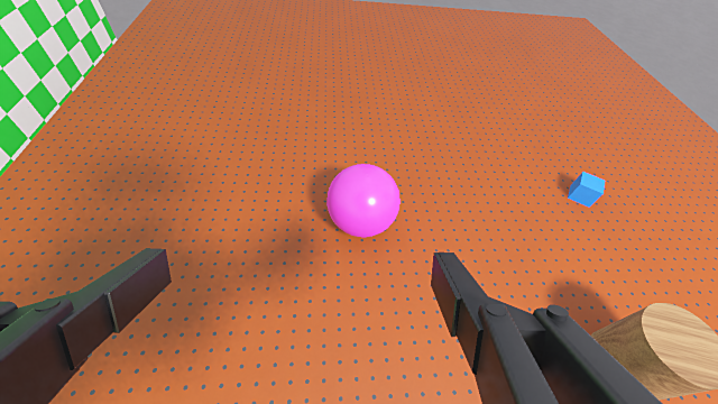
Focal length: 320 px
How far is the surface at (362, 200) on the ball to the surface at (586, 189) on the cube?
approx. 0.221 m
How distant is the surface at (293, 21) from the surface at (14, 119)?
approx. 0.39 m
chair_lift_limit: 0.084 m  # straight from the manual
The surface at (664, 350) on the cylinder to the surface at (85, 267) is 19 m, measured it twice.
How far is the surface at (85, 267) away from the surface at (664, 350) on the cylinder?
About 0.367 m, going by the photo. Is 19 m a typo?
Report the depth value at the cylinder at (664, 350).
approx. 0.179 m
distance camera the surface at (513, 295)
approx. 0.246 m
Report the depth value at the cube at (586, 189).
approx. 0.301 m
